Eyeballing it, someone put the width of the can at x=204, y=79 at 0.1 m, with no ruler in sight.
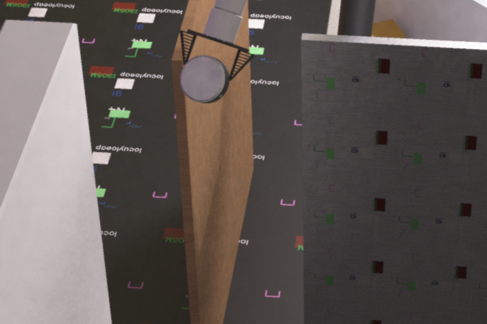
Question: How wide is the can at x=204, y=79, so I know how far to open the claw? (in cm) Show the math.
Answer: Depth ≈ 270.1 cm
Edge pixels: (180, 79), (227, 79)
Span in pixels = 227 − 180 = 47 px
Focal length ≈ 1520 px
Real span = depth × span in pixels / focal length = 270.1 × 47 / 1520 = 8.4 cm
